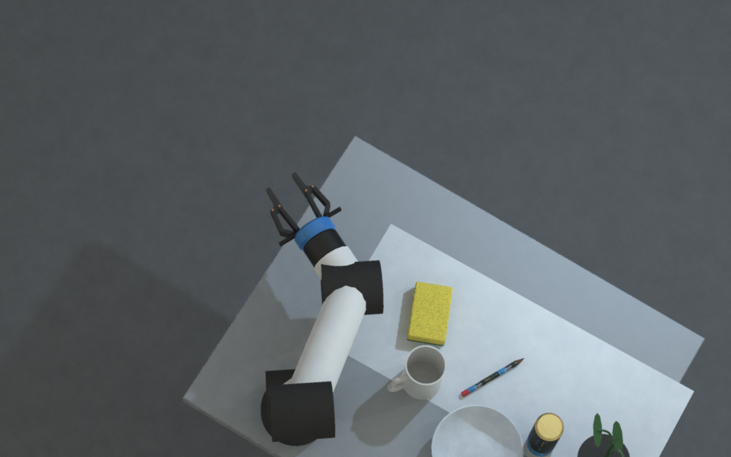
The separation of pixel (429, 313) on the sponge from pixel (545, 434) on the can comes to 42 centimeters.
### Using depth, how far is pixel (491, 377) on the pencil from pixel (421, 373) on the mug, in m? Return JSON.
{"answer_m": 0.16}

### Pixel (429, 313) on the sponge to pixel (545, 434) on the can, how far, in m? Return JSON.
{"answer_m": 0.42}

